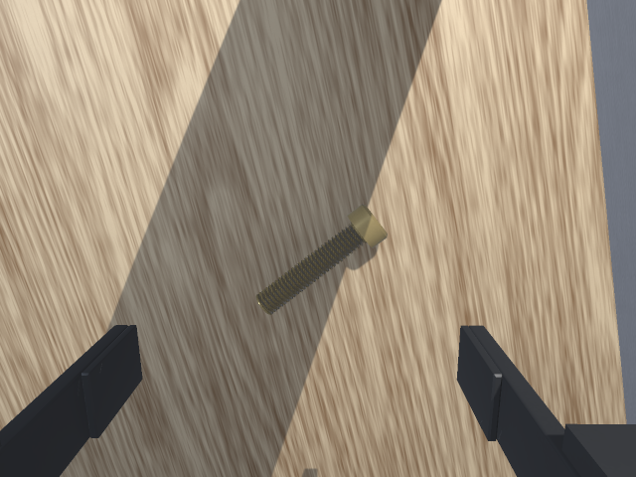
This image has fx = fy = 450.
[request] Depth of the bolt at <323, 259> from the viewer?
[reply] 266 mm
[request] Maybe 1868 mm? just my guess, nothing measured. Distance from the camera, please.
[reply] 266 mm
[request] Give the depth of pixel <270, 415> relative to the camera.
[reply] 308 mm
